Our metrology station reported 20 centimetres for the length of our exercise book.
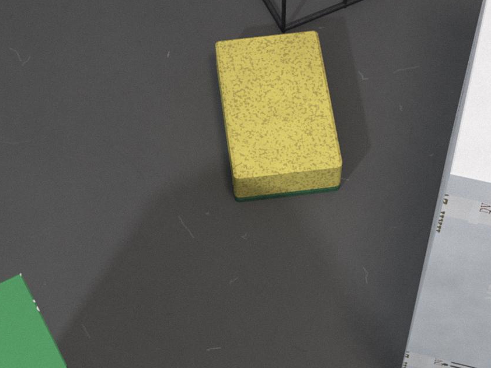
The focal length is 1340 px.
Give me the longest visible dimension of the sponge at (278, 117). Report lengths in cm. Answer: 12
